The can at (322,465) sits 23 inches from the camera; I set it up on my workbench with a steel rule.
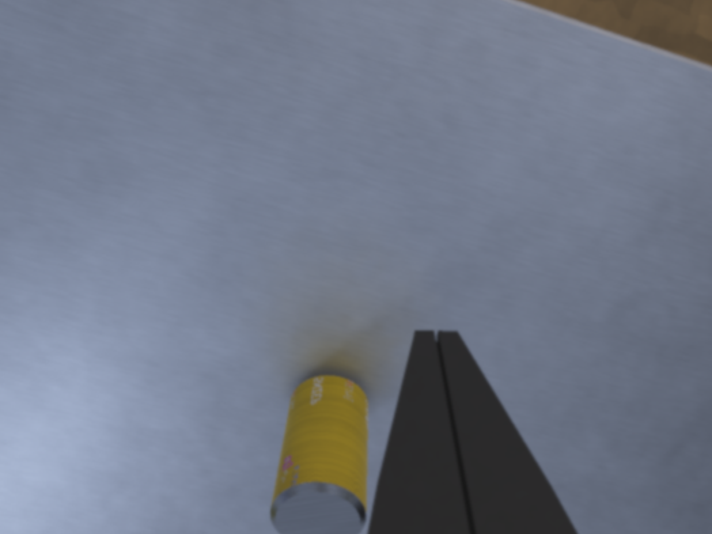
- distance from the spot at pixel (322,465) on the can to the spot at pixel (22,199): 15.2 inches
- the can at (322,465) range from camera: 23 inches
